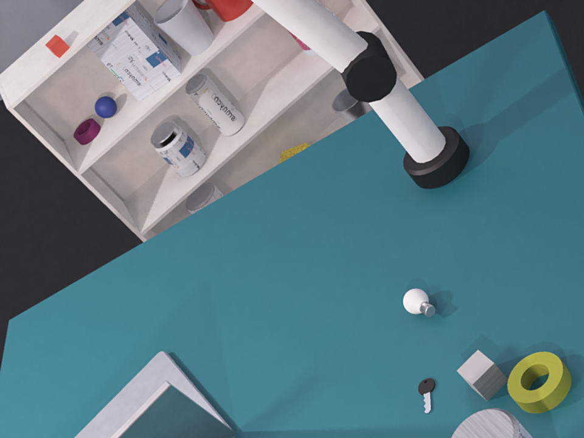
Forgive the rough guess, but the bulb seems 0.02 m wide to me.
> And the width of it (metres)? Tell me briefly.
About 0.03 m across.
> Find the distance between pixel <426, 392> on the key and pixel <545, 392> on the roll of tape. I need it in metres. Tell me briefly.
About 0.16 m, straight-line.
